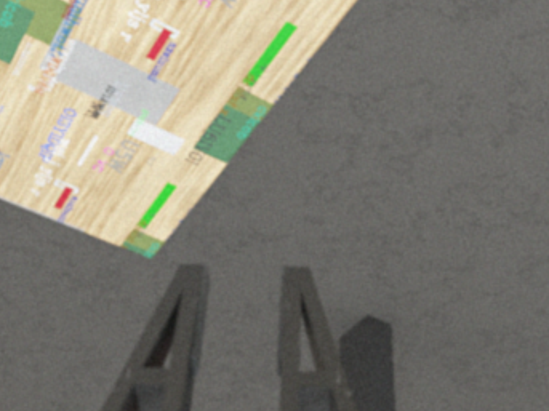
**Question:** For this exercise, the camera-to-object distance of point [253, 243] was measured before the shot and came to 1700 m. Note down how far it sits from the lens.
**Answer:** It looks closer to 1685 millimeters, so I'd double-check that 1700 m.

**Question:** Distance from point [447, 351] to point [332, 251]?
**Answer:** About 442 millimeters

